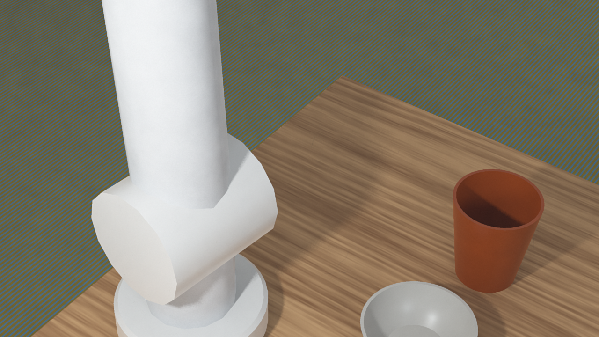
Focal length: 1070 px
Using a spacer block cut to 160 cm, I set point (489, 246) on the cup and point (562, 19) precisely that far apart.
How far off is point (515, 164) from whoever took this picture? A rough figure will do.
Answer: roughly 85 cm
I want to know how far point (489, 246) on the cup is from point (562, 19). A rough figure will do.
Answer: 160 cm
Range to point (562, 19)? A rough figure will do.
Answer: roughly 221 cm
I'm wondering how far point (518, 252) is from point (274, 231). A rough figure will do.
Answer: roughly 18 cm
